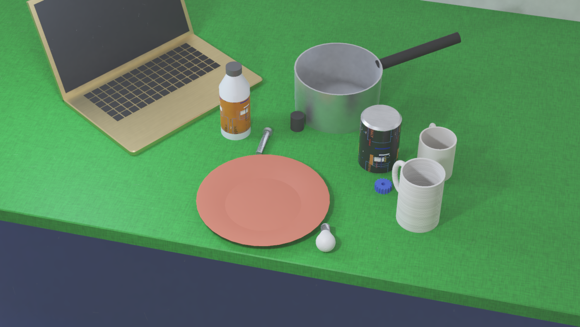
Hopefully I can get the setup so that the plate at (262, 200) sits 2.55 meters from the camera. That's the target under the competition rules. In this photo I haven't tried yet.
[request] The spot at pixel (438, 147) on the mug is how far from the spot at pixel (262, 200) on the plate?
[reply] roughly 0.34 meters
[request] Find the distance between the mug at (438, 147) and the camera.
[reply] roughly 1.94 meters
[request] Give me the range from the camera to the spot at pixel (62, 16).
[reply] roughly 2.04 meters
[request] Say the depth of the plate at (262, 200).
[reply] roughly 1.87 meters
